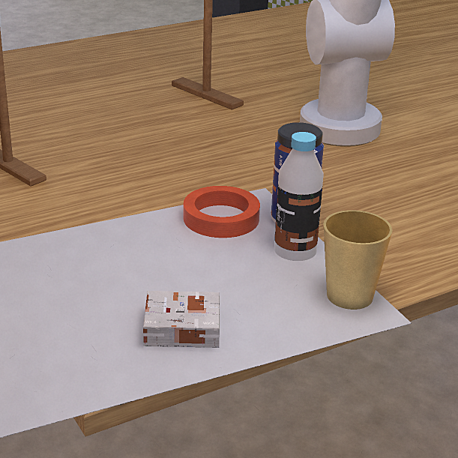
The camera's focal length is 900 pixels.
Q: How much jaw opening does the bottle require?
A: 5.5 cm.
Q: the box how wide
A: 8.5 cm.
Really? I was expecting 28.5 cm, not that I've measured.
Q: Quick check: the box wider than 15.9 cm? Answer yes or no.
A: No.
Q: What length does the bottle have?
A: 17.1 cm.
